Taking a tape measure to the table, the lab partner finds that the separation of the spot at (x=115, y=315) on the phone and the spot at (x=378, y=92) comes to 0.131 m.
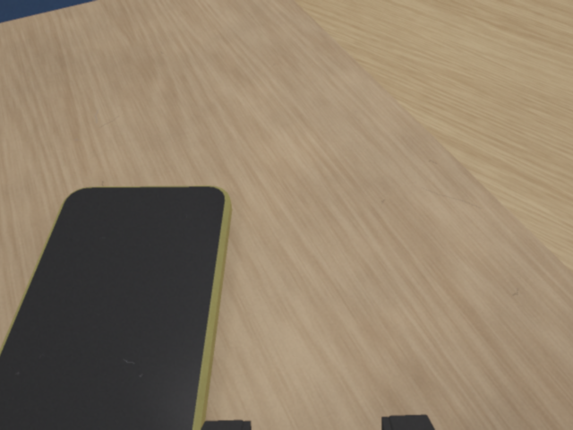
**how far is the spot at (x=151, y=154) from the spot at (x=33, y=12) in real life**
1.844 m

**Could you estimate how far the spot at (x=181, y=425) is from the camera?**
That's 0.109 m.

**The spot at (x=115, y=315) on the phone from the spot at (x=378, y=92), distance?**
I get 0.131 m.

